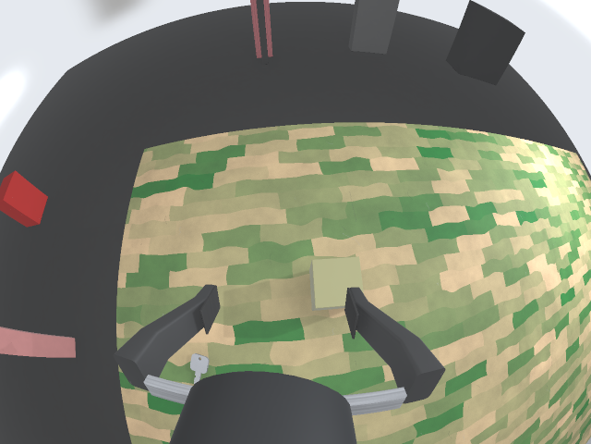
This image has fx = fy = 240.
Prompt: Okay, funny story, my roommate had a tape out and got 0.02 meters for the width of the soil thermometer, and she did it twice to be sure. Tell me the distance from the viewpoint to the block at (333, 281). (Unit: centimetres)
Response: Around 24.2 centimeters.

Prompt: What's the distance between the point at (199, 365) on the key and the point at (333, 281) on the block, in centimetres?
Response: About 20.1 centimeters apart.

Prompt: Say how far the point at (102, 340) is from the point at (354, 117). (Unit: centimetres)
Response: They're about 201 centimeters apart.

